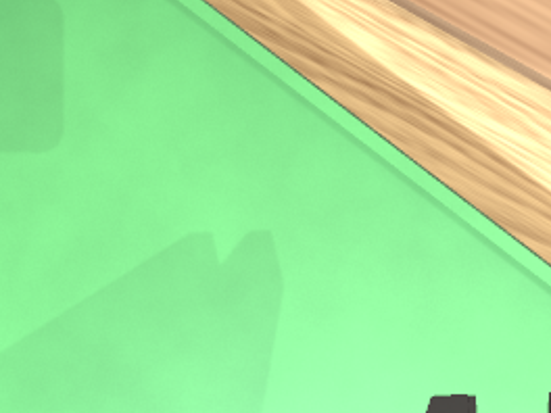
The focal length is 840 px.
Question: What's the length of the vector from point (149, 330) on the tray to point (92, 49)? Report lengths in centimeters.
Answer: 9.6 cm

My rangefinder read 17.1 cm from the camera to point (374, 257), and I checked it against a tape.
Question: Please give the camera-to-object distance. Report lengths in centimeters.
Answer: 17.1 cm

